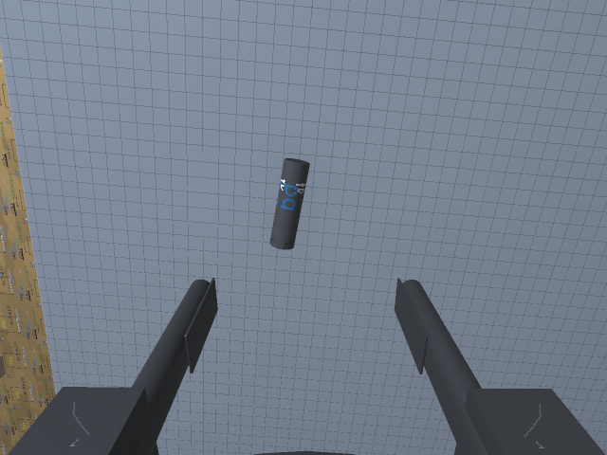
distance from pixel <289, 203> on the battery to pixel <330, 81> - 0.067 m
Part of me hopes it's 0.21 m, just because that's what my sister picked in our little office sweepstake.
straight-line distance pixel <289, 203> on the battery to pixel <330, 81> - 0.067 m
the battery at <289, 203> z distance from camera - 0.194 m
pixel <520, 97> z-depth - 0.19 m
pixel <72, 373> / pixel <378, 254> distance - 0.224 m
